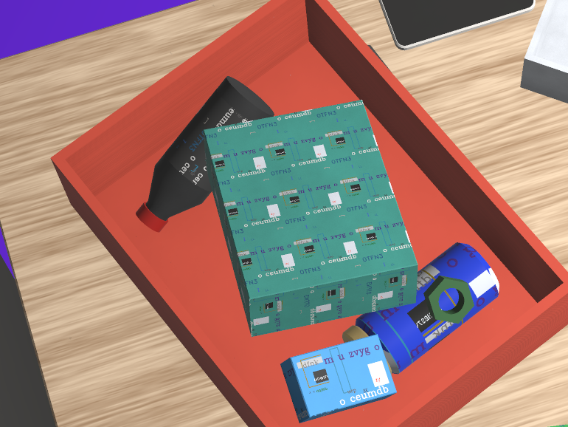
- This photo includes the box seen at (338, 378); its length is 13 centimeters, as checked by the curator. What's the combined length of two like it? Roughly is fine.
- 26 centimeters.
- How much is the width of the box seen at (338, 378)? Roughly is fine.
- 8 centimeters.
